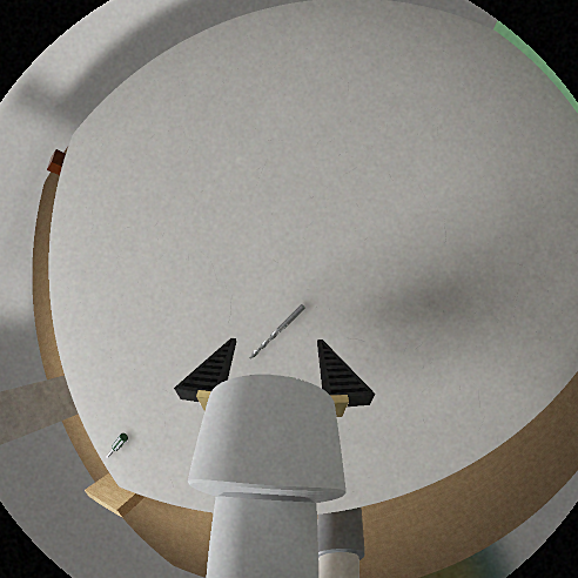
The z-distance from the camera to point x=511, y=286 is 16 centimetres.
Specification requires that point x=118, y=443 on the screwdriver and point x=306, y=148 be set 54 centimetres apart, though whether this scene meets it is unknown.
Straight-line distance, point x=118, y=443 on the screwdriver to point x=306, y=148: 53 centimetres.
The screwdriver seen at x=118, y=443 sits 23 centimetres from the camera.
